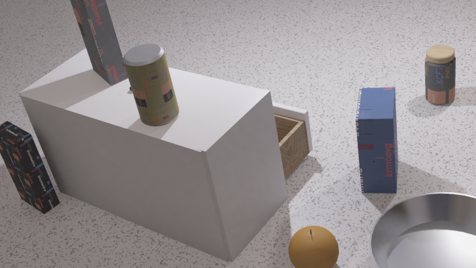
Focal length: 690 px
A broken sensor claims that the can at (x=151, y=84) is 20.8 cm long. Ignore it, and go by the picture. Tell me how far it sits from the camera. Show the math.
Physical span ≈ 13.3 cm
Edge pixels: (140, 45), (161, 125)
Span in pixels = √((161 - 140)² + (125 - 45)²) = 83 px
Depth = focal length × physical span / span in pixels = 690 × 13.3 / 83 = 110.6 cm
